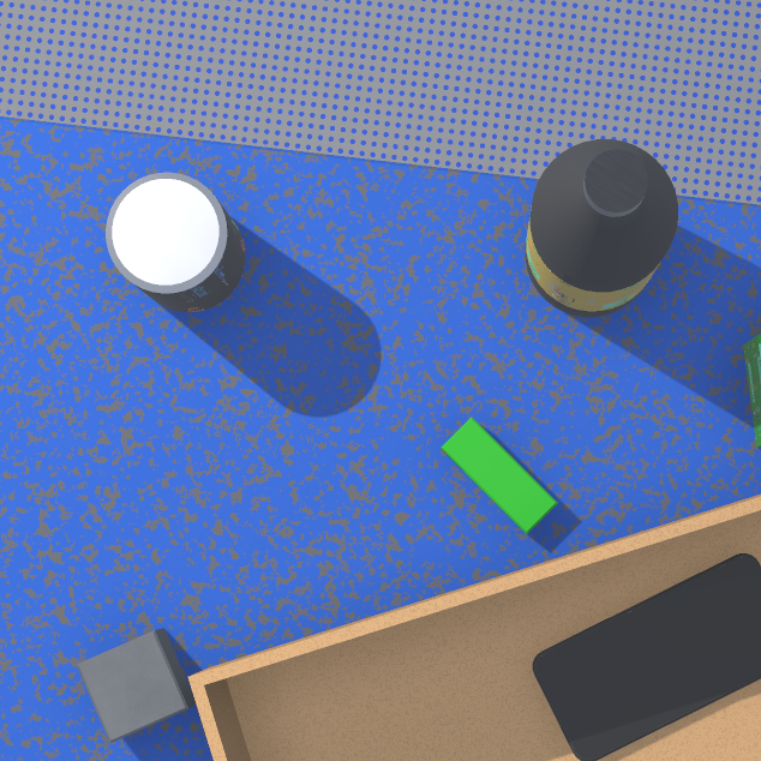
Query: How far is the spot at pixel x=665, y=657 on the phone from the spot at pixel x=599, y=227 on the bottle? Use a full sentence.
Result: The spot at pixel x=665, y=657 on the phone and the spot at pixel x=599, y=227 on the bottle are 0.32 metres apart.
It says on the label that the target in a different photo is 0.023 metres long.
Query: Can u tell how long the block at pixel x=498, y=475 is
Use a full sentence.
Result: Along its longest axis, the block at pixel x=498, y=475 measures 0.07 metres.
